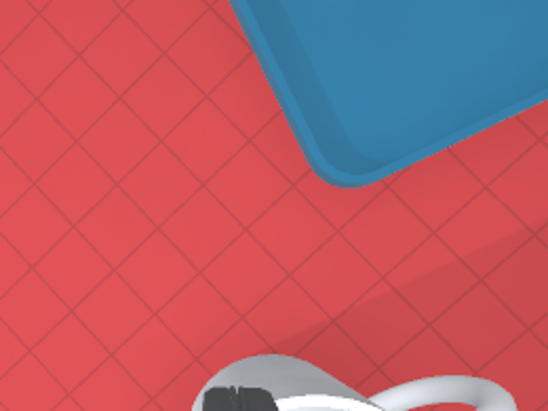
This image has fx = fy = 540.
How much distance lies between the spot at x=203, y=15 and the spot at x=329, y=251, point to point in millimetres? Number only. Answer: 122
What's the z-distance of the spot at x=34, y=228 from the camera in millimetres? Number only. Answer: 239
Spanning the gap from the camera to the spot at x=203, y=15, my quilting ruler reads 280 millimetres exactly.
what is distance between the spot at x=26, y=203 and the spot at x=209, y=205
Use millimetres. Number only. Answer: 92
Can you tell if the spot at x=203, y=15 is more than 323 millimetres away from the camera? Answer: No.
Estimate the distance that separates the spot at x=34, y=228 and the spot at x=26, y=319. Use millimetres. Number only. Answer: 46
